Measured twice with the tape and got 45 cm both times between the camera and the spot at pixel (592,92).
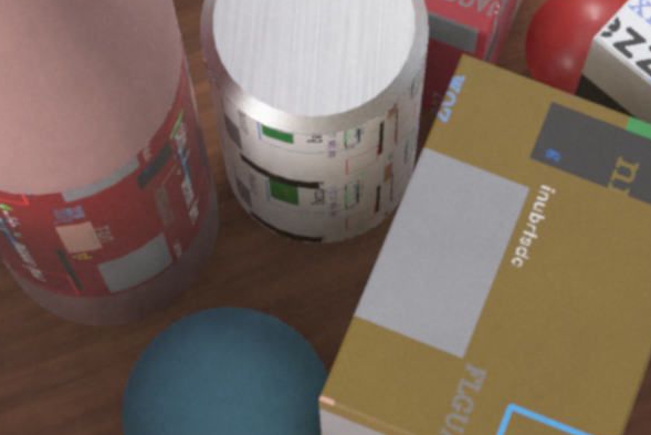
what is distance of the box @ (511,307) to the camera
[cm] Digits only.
40

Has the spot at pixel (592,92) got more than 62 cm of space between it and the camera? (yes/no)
no

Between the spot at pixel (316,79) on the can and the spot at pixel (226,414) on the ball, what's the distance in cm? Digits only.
9

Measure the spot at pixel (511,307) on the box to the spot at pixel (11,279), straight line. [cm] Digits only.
21

